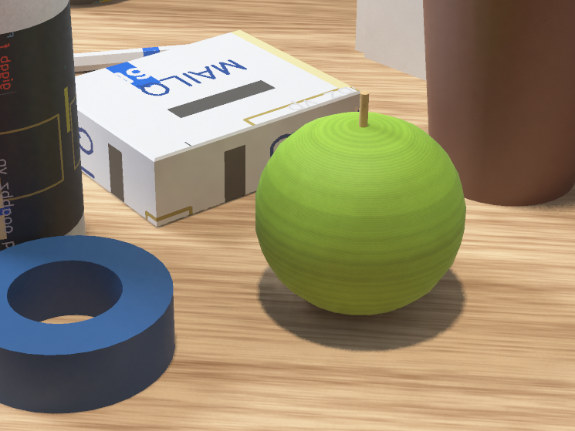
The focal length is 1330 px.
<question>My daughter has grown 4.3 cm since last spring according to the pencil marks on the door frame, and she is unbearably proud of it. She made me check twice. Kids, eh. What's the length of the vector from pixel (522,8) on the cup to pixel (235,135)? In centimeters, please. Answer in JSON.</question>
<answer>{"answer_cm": 10.1}</answer>
